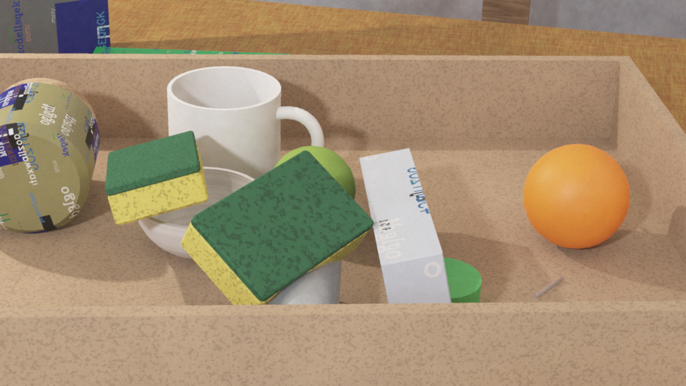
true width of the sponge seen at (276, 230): 0.069 m
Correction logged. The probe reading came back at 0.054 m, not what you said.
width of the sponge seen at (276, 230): 0.054 m
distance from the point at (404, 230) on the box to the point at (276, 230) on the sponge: 0.064 m
